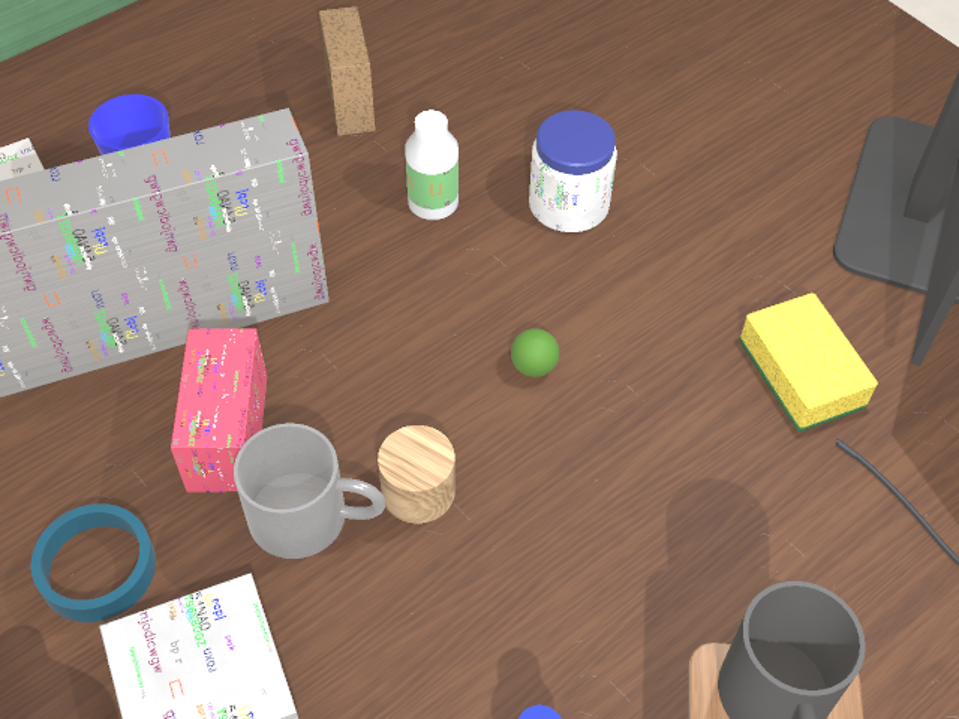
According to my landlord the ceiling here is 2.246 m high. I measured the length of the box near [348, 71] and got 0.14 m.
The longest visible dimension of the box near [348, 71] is 0.14 m.
